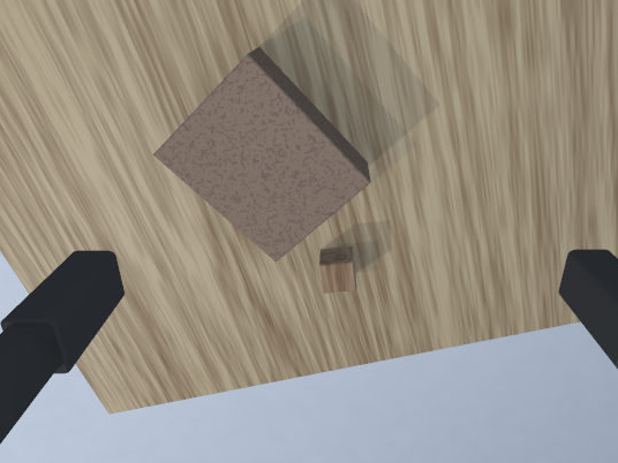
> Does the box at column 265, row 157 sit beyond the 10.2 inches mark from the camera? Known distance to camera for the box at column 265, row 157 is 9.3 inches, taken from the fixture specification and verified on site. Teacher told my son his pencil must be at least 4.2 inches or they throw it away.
No.
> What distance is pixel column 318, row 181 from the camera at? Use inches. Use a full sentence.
Seen from the camera, pixel column 318, row 181 lies at a depth of 9.5 inches.
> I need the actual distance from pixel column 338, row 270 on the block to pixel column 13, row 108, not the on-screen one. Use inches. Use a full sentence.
The segment joining pixel column 338, row 270 on the block and pixel column 13, row 108 has a length of 8.1 inches.
